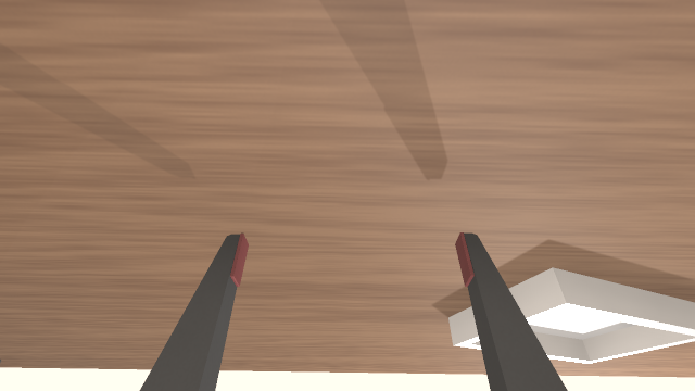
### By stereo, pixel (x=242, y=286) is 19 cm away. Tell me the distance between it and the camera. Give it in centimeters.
19 centimeters

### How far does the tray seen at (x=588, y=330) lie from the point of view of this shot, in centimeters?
about 23.9 centimeters

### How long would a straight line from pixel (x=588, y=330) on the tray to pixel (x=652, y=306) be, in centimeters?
about 6.7 centimeters

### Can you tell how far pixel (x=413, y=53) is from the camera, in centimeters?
about 7.9 centimeters

